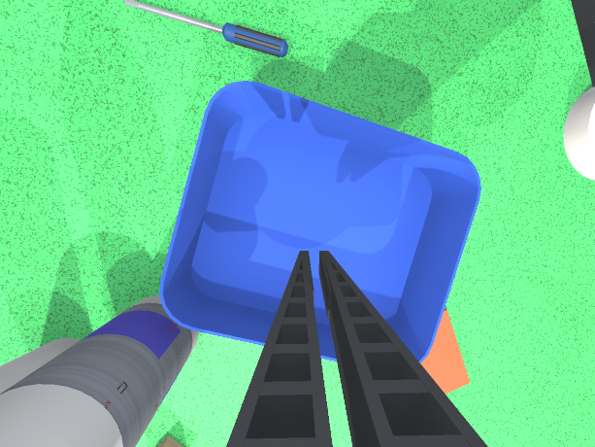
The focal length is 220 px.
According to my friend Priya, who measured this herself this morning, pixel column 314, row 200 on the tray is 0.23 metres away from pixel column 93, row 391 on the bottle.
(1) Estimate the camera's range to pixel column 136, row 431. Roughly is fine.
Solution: ~0.15 metres
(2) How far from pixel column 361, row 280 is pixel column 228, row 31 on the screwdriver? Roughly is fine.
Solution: ~0.31 metres
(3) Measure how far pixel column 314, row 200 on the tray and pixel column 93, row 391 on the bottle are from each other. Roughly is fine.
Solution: 0.23 metres
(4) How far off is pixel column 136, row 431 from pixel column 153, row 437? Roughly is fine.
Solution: ~0.18 metres
